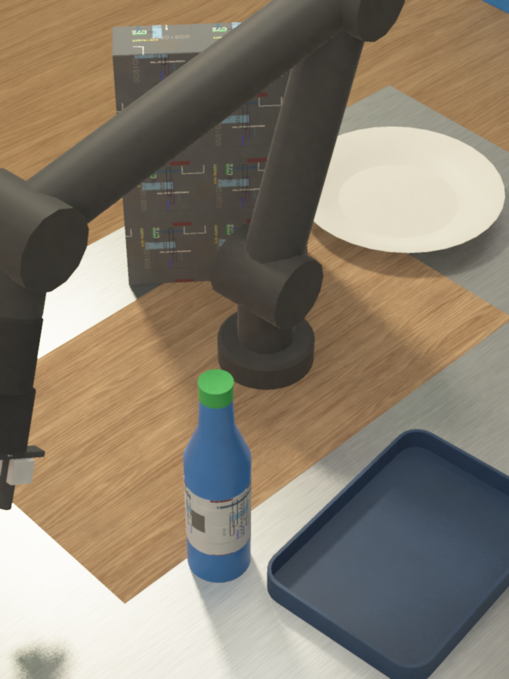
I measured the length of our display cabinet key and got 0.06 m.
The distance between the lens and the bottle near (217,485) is 1.26 m.
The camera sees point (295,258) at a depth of 1.46 m.
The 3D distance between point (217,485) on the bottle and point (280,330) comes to 0.29 m.
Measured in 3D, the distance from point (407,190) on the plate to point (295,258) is 0.38 m.
